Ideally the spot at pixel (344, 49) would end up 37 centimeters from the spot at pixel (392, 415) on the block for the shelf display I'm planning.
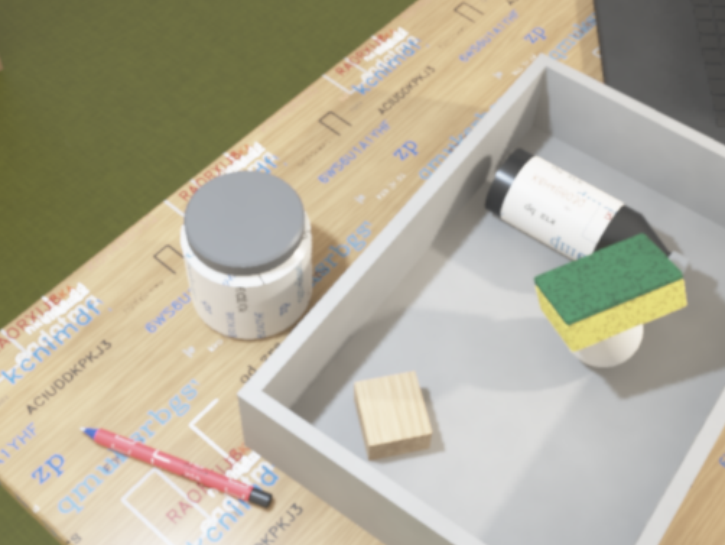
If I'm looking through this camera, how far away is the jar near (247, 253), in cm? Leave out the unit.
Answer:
71.8
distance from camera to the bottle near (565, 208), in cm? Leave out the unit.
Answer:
79.6
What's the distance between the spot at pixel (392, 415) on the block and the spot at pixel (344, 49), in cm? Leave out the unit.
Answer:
126.6
